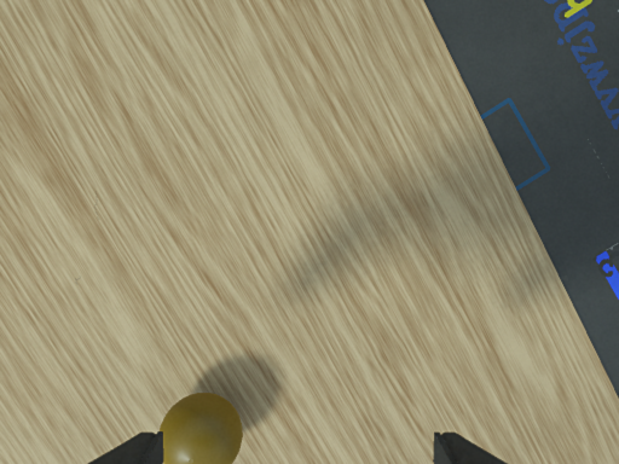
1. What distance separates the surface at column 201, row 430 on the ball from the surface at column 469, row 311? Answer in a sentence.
The straight-line distance between the surface at column 201, row 430 on the ball and the surface at column 469, row 311 is 13.9 centimeters.
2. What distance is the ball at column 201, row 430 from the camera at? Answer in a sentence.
The ball at column 201, row 430 sits 20.2 centimeters from the camera.
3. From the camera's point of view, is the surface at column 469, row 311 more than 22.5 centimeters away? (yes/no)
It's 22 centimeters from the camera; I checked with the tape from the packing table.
no
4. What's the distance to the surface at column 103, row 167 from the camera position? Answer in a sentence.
The z-distance from the camera to the surface at column 103, row 167 is 21 centimeters.
